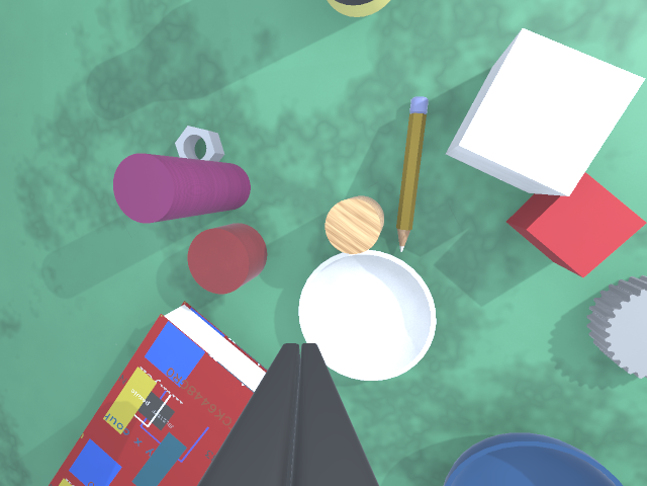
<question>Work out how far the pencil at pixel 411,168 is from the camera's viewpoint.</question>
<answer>About 21.4 centimetres</answer>
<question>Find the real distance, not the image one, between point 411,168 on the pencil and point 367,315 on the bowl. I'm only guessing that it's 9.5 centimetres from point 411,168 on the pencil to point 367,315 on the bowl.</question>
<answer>About 9.9 centimetres</answer>
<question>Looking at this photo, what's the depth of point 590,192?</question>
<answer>About 17.2 centimetres</answer>
